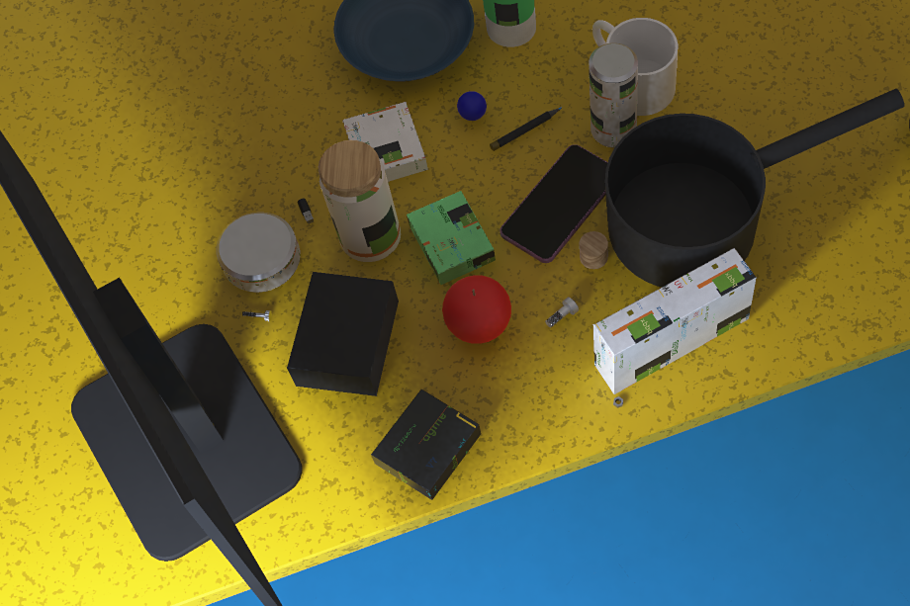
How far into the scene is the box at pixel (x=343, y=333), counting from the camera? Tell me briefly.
148 centimeters, roughly.
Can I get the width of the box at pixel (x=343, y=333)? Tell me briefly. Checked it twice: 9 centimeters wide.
I'll go with the given 9 centimeters.
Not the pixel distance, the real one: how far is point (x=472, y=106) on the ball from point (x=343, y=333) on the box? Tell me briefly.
Straight line: 31 centimeters.
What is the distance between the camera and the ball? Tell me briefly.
The camera is 157 centimeters from the ball.
